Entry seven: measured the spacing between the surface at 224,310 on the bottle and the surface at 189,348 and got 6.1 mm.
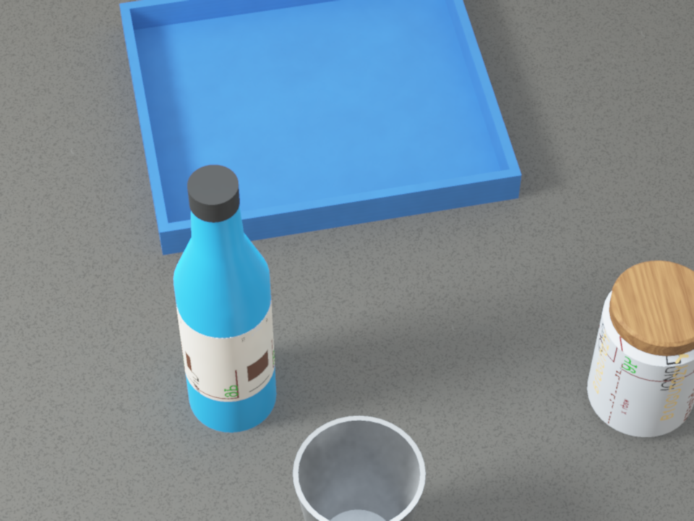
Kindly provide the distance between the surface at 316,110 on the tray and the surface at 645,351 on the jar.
37 cm.
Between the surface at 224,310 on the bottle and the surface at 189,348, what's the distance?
About 6.1 cm, going by the photo. Is 6.1 mm a typo?
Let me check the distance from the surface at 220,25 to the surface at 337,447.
44.6 cm.
